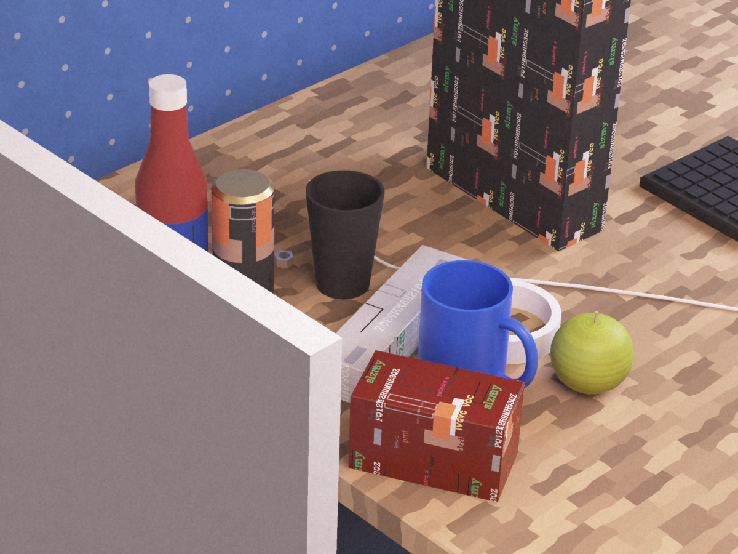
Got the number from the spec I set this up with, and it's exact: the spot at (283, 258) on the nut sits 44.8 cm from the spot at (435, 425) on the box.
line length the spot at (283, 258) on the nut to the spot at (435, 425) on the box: 44.8 cm
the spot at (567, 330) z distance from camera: 214.5 cm
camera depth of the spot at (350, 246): 226.3 cm
